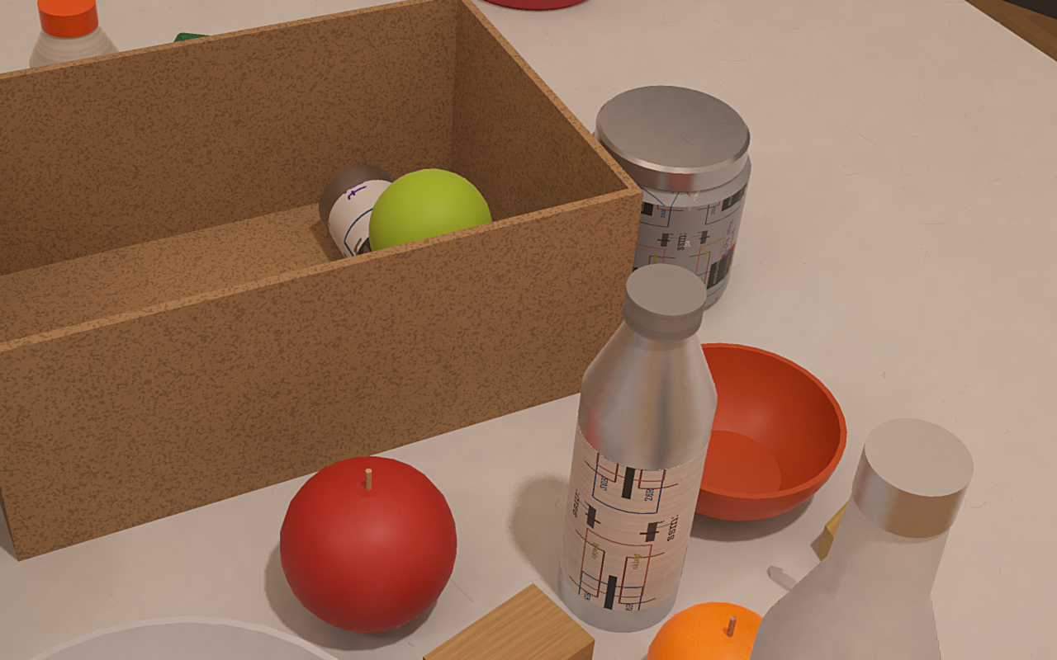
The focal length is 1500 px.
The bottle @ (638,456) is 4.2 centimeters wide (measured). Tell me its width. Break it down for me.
Actual size ≈ 4.2 cm (given)
Answer: 4.2 cm
